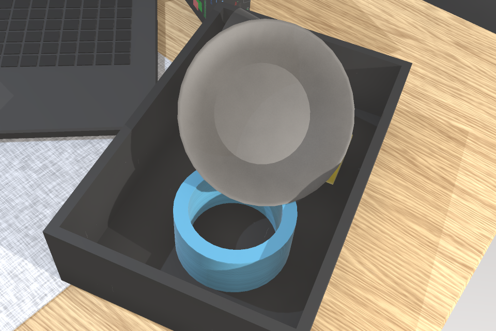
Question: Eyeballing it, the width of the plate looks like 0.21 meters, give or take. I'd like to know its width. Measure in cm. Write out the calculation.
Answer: Distance ~ 48.0 cm
Opposite edges: (177, 112), (354, 112)
Apparent size = 354 - 177 = 177 px
Focal length ~ 600 px
Physical size = distance * apparent size / focal length = 48.0 * 177 / 600 = 14.2 cm
